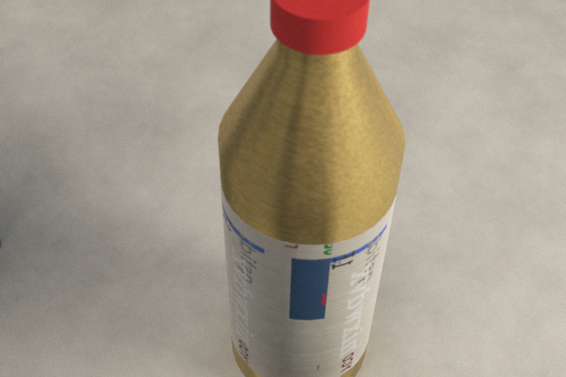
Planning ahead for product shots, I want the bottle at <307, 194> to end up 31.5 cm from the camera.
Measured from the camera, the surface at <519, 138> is 48.6 cm away.
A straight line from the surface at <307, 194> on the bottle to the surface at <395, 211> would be 19.5 cm long.
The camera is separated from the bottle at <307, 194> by 26.1 cm.
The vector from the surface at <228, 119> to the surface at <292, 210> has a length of 4 cm.
